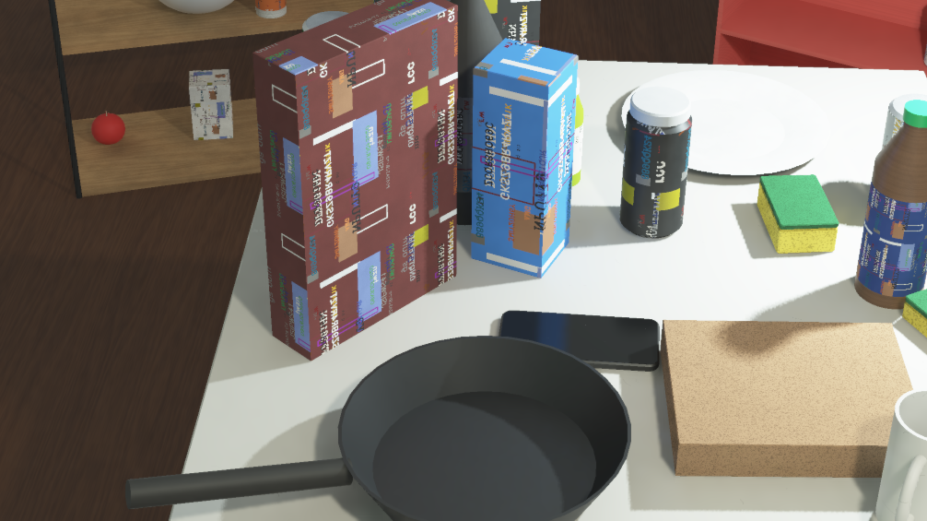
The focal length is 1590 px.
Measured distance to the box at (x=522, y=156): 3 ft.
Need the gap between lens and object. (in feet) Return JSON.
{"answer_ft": 3}
